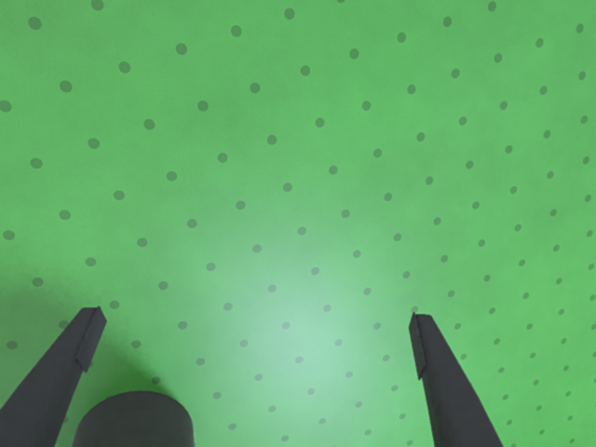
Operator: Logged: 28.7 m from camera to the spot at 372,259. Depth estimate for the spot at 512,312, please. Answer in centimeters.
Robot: 33.3cm or so.
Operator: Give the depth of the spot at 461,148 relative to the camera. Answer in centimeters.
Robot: Somewhere near 27.8cm.
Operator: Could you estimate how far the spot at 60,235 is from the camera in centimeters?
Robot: That's 23.4cm.
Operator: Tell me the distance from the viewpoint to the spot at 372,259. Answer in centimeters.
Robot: I think there's been a mix-up: it looks like 28.7cm, not 28.7 m.
